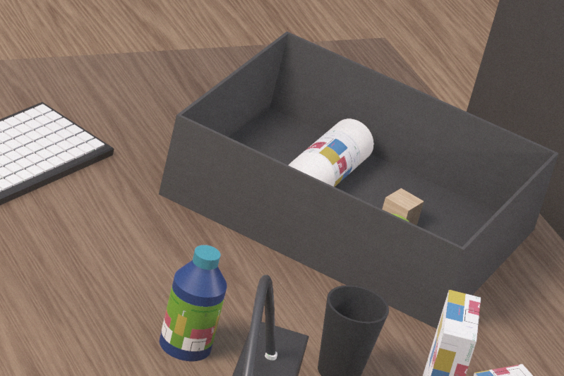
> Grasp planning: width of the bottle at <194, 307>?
It's about 6 centimetres across.
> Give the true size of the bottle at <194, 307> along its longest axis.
Roughly 14 centimetres at its longest.
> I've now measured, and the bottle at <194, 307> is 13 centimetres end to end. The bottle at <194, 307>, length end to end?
13 centimetres.
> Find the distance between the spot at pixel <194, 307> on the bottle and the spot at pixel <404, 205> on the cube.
It comes to 42 centimetres.
